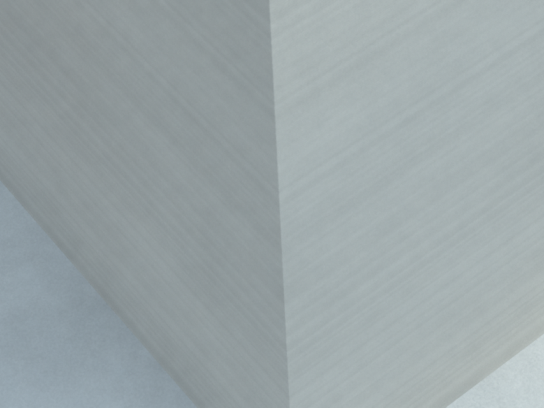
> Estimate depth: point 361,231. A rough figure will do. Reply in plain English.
It's roughly 33 cm from the lens.
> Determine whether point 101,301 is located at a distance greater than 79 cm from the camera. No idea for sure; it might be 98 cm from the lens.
no
